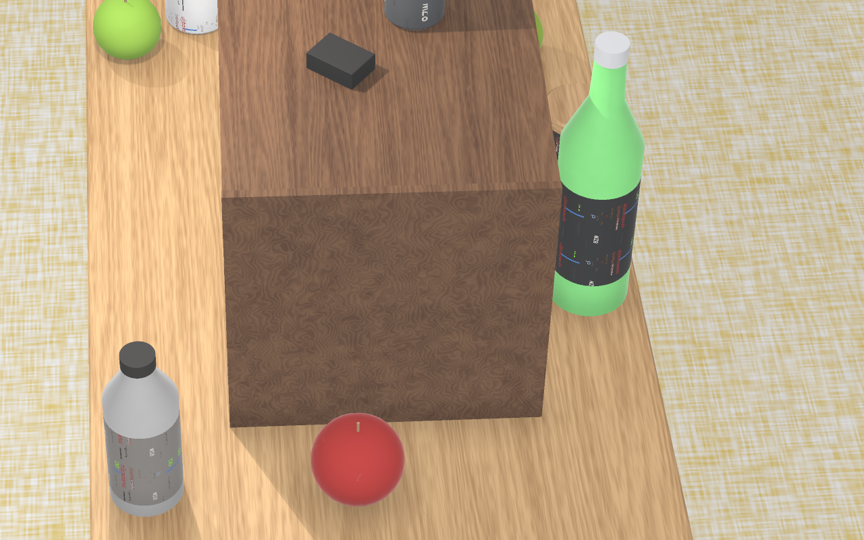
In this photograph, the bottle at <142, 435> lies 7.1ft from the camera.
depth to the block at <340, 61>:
7.3ft
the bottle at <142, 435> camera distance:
7.1ft
